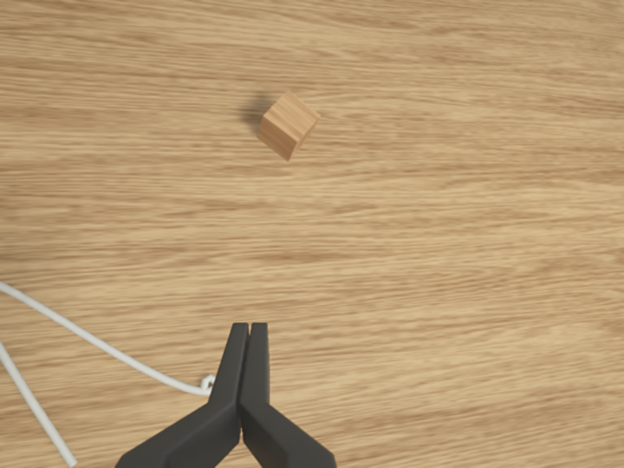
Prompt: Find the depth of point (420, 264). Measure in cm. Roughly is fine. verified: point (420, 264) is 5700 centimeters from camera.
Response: That 5700 centimeters doesn't fit this picture. I'd estimate 38 centimeters.

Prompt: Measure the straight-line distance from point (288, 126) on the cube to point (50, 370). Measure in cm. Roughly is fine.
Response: about 22 centimeters

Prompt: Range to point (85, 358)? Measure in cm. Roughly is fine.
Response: about 30 centimeters

